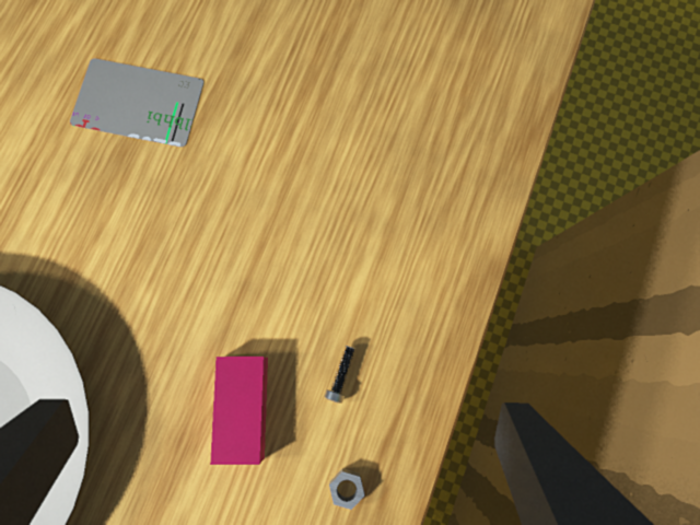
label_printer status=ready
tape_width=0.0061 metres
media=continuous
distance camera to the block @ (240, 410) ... 0.302 metres
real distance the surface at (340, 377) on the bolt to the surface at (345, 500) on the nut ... 0.073 metres
